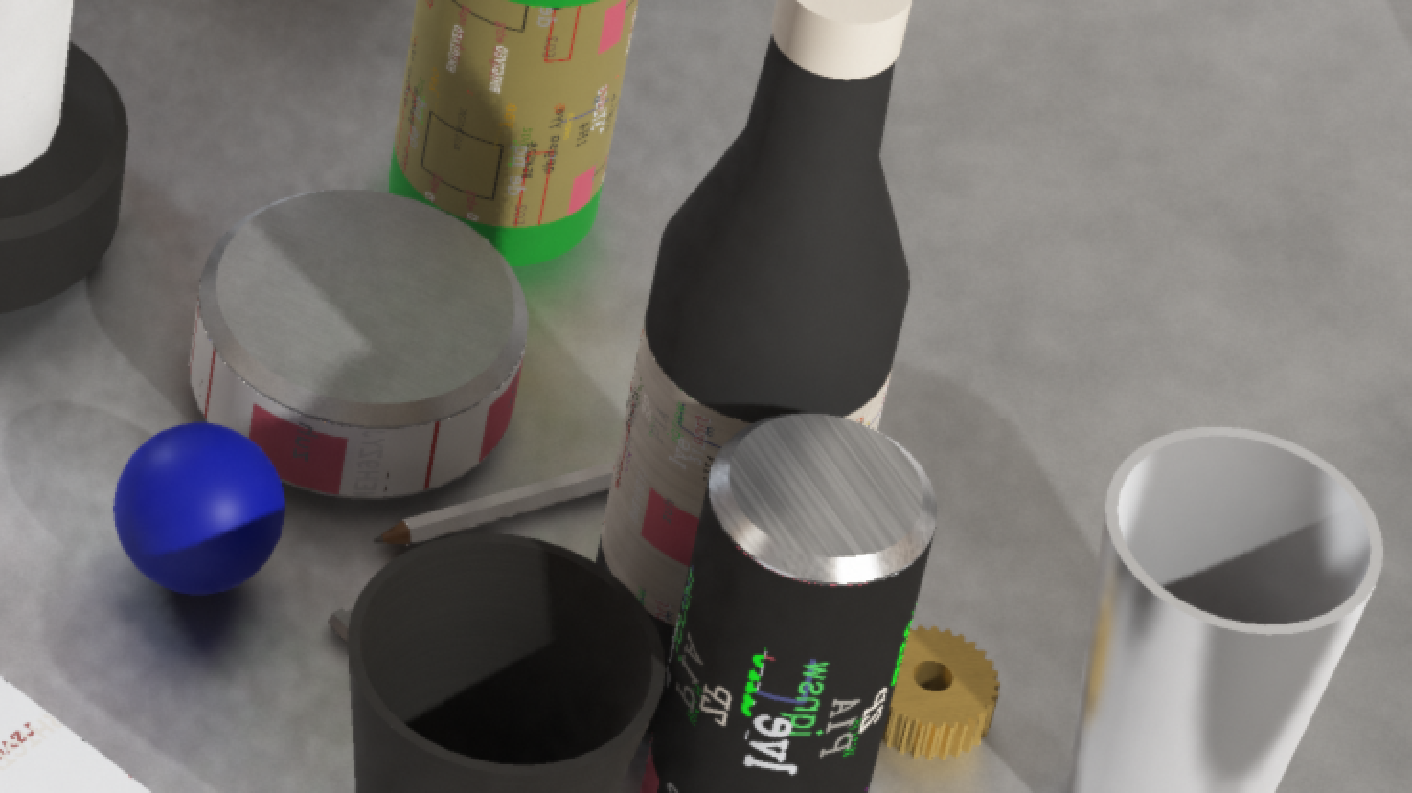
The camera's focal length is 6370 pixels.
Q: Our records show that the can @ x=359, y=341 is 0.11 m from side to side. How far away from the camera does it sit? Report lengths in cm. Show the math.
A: True size ~ 11.0 cm, as given
Edges: (196, 322), (519, 366)
Size in pixels = sqrt((519 - 196)**2 + (366 - 322)**2) = 326 px
Depth = focal length * true size / size in pixels = 6370 * 11.0 / 326 = 214.9 cm
